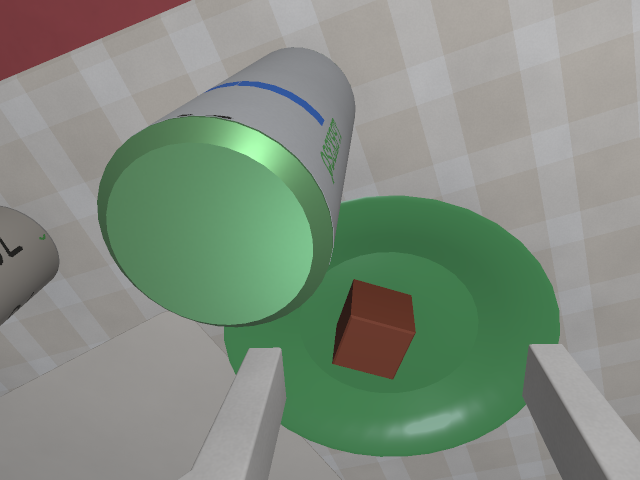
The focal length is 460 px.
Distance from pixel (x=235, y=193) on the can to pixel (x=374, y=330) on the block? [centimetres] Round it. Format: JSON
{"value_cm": 15}
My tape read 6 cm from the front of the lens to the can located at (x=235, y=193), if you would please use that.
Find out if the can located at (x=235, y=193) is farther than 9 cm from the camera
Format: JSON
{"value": false}
